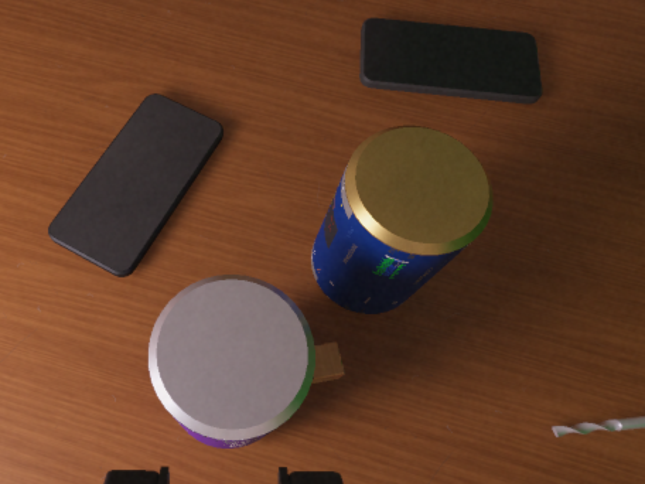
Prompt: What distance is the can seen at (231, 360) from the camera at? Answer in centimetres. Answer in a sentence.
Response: The z-distance from the camera to the can seen at (231, 360) is 21.6 cm.

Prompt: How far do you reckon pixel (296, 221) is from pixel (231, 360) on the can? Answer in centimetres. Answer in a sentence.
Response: From pixel (231, 360) on the can to pixel (296, 221) it is 17.1 cm.

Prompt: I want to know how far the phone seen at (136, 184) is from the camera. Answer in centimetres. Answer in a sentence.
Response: The distance between the lens and the phone seen at (136, 184) is 35.2 cm.

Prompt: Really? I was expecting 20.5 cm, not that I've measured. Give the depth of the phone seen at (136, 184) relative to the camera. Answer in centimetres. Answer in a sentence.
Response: The phone seen at (136, 184) has a depth from the camera of 35.2 cm.

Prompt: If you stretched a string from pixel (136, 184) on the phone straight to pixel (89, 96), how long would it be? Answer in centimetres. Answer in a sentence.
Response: The segment joining pixel (136, 184) on the phone and pixel (89, 96) has a length of 9.4 cm.

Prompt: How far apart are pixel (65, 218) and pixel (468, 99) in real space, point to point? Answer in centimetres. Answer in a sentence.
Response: Measured in 3D, the distance from pixel (65, 218) to pixel (468, 99) is 32.4 cm.

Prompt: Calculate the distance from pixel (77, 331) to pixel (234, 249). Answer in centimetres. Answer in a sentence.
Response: Going straight from pixel (77, 331) to pixel (234, 249) covers 11.9 cm.

